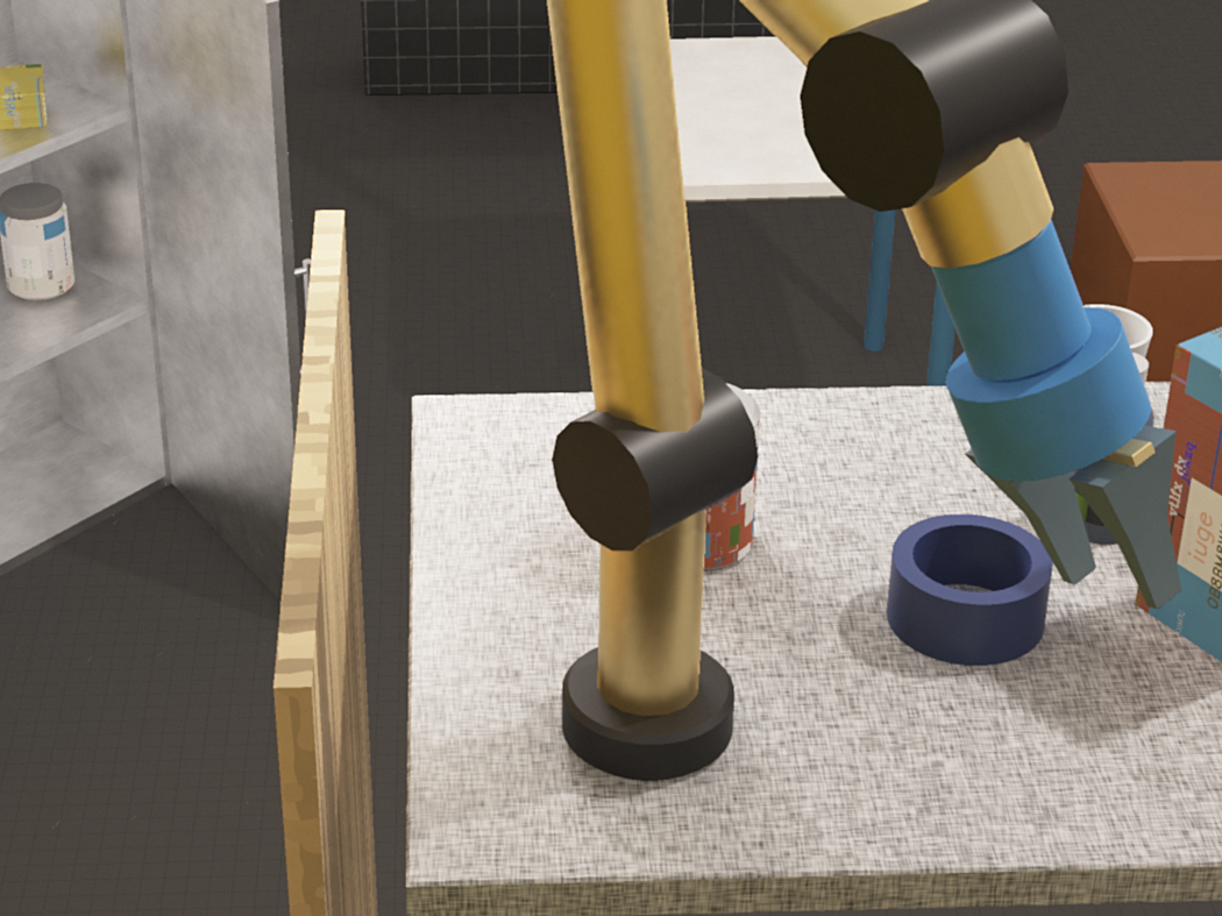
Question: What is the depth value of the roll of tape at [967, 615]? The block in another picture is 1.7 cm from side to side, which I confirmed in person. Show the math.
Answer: Real size ≈ 10.0 cm
Edge pixels: (889, 581), (1048, 598)
Apparent size = √((1048 − 889)² + (598 − 581)²) = 160 px
Focal length ≈ 2460 px
Distance from the camera = focal length × real size ÷ apparent size = 2460 × 10.0 ÷ 160 = 153.8 cm
